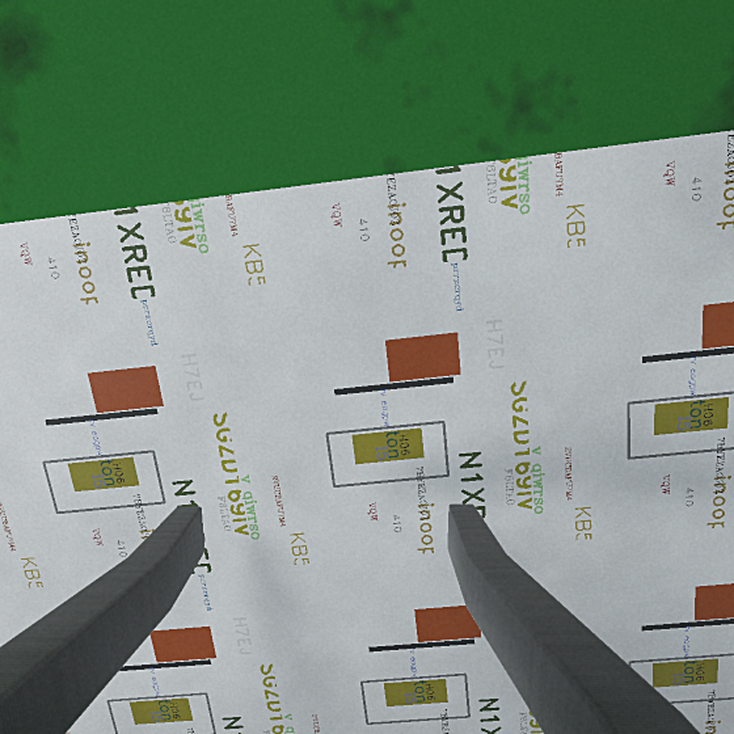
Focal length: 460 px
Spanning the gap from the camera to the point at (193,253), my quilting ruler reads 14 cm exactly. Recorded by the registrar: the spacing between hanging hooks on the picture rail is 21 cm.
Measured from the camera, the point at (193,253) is 14 cm away.
